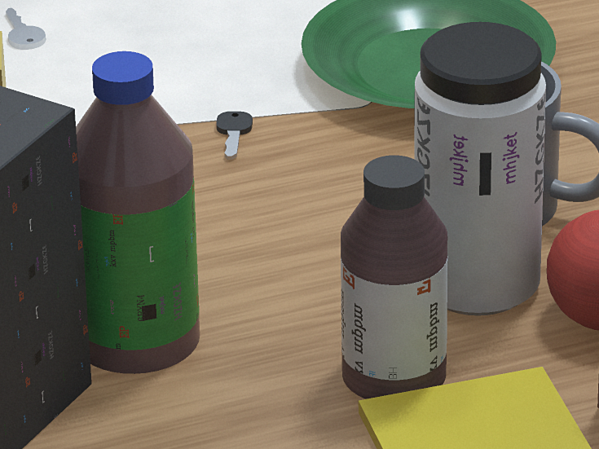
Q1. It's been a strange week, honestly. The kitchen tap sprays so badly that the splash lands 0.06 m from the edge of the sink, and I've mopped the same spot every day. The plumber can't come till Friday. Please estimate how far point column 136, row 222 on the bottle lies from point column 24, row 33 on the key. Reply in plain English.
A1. The straight-line distance between point column 136, row 222 on the bottle and point column 24, row 33 on the key is 0.36 m.

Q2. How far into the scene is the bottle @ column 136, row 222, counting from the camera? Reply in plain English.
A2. The distance from the camera to the bottle @ column 136, row 222 is 1.68 m.

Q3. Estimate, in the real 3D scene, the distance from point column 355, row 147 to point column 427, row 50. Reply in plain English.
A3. The vector from point column 355, row 147 to point column 427, row 50 has a length of 0.2 m.

